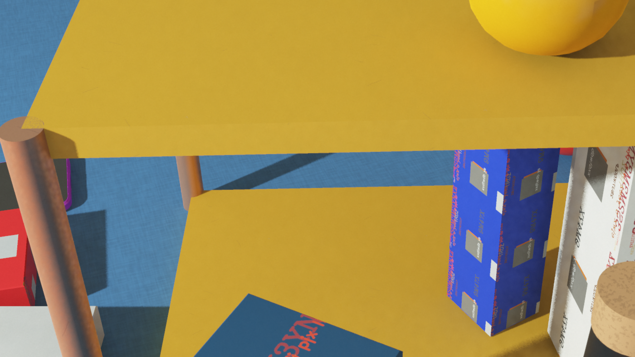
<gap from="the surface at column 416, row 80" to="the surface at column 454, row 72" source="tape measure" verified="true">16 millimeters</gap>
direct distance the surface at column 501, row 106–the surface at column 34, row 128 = 176 millimeters
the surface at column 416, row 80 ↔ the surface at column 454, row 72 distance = 16 millimeters
